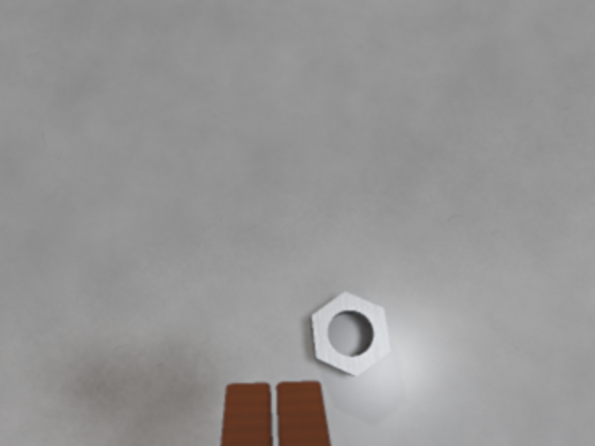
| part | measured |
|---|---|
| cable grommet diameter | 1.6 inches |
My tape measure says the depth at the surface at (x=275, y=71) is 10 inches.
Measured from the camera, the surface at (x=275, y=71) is 10 inches away.
